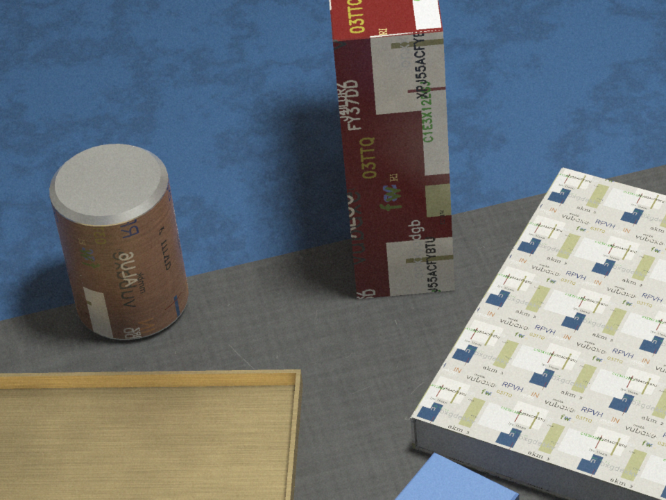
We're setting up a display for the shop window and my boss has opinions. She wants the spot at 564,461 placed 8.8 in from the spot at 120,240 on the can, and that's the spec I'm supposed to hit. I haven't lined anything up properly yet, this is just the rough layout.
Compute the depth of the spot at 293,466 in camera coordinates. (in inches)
46.3
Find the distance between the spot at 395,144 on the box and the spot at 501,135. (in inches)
8.5
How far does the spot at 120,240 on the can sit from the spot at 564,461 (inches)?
11.9
